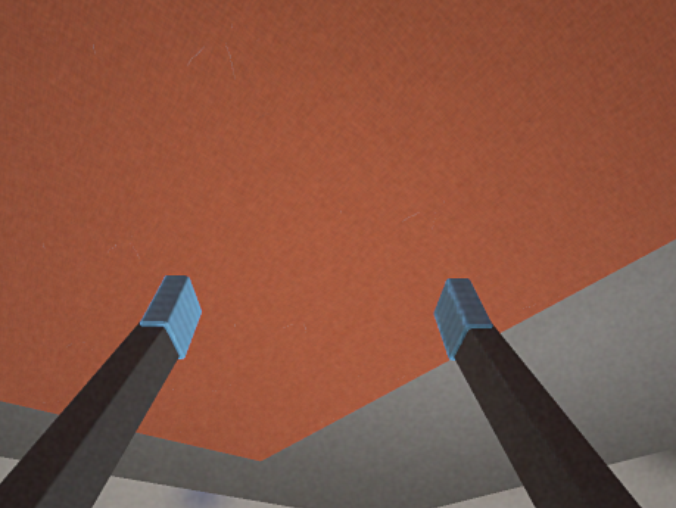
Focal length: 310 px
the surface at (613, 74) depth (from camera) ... 26.4 centimetres.
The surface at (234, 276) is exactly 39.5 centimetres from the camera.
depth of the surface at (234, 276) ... 39.5 centimetres.
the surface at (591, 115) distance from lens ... 28.5 centimetres.
